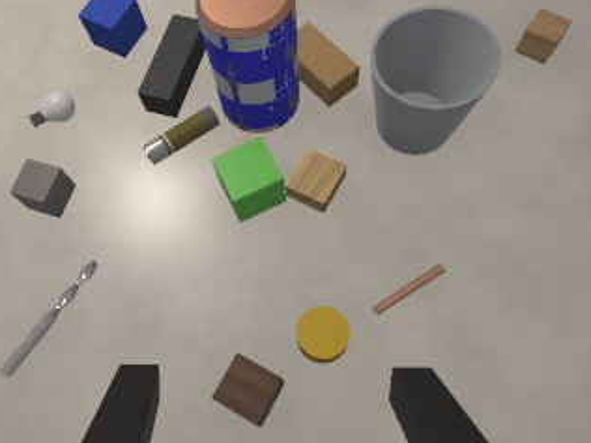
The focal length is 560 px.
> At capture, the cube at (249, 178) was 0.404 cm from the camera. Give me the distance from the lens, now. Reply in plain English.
I think there's been a mix-up: it looks like 0.404m, not 0.404 cm.
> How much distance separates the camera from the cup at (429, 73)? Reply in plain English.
Approximately 0.451m.
